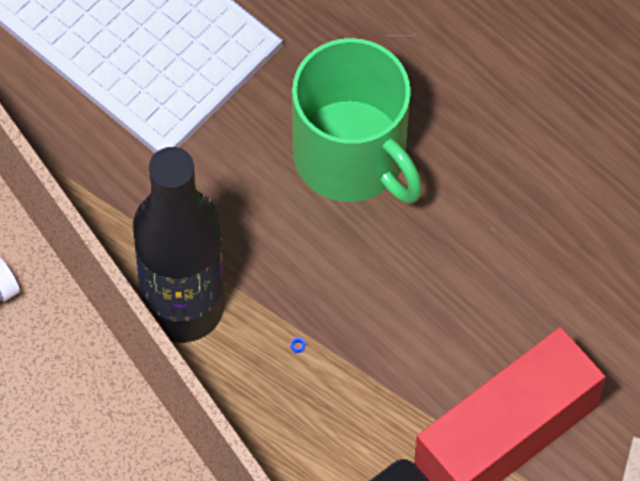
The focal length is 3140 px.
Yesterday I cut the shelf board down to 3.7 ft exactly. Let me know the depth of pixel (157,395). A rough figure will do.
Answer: 7 ft
